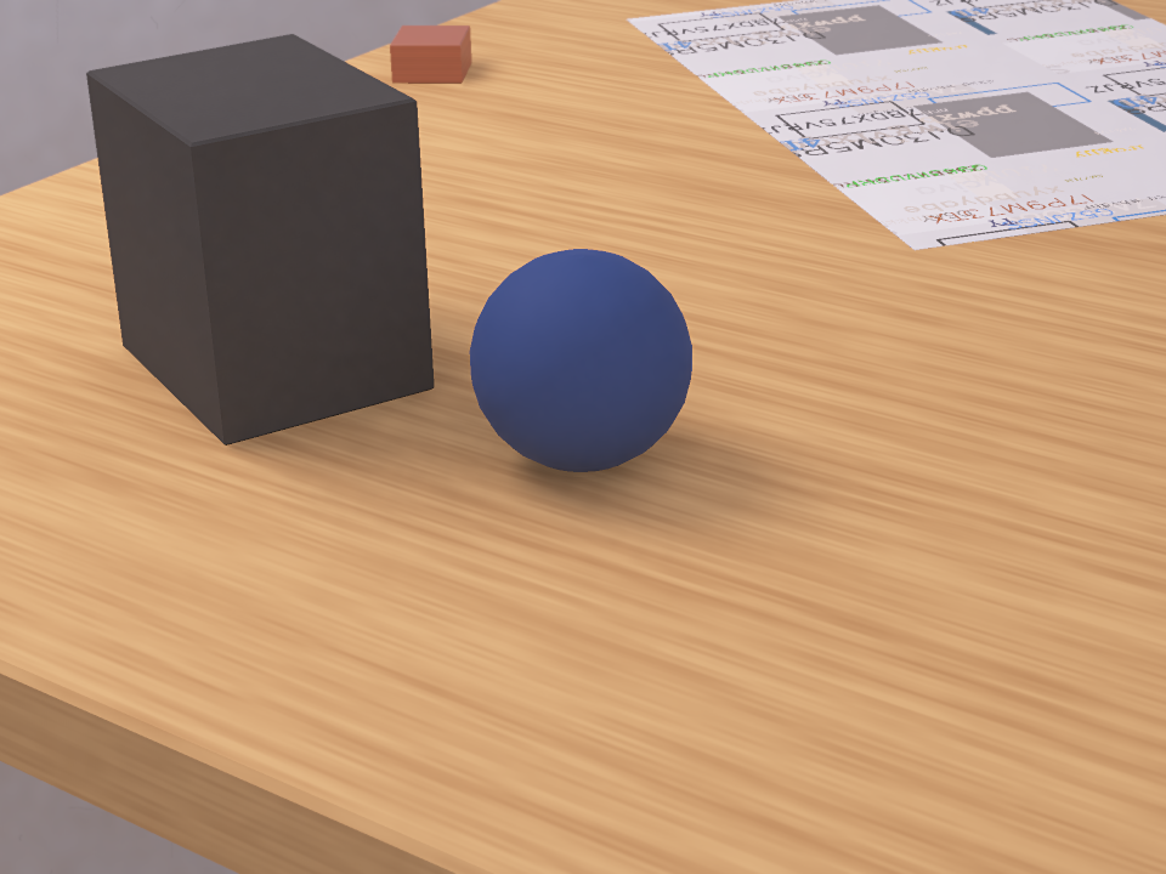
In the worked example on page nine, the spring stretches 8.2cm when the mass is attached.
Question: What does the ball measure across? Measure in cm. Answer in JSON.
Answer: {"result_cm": 5.5}

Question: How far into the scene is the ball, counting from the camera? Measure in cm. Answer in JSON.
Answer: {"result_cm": 49.6}

